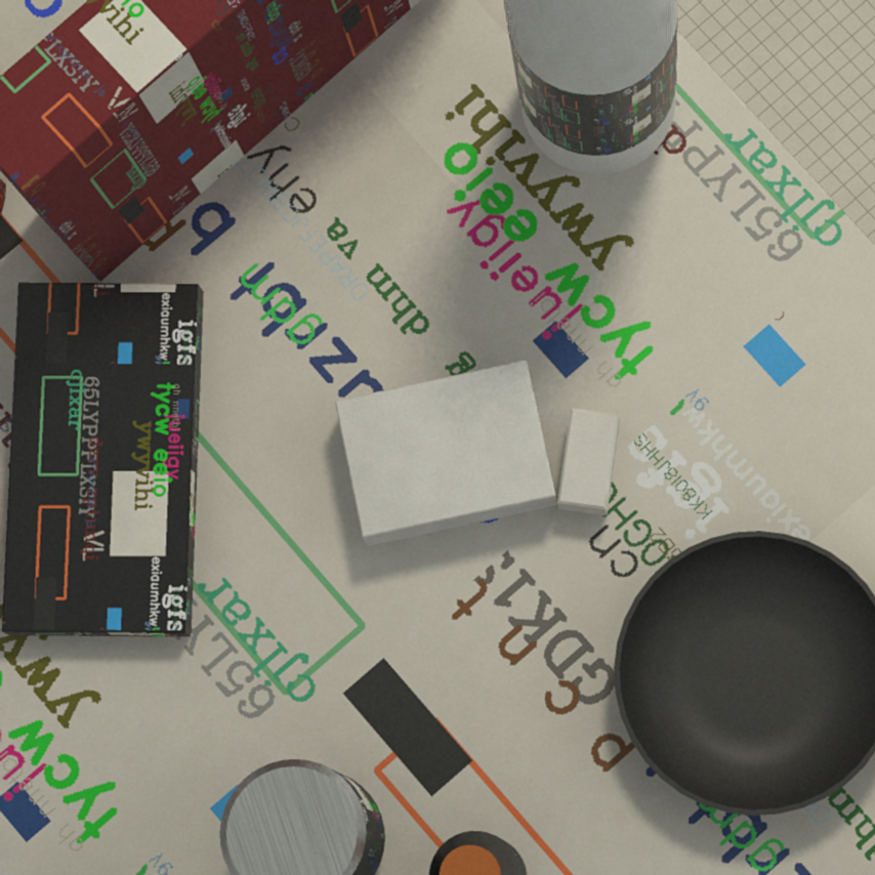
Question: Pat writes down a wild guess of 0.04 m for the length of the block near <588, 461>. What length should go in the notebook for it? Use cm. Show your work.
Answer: Depth ~ 153.8 cm
Opposite edges: (581, 512), (595, 412)
Apparent span = sqrt((595 - 581)**2 + (512 - 412)**2) = 101 px
Focal length ~ 2820 px
Actual span = depth * apparent span / focal length = 153.8 * 101 / 2820 = 5.5 cm
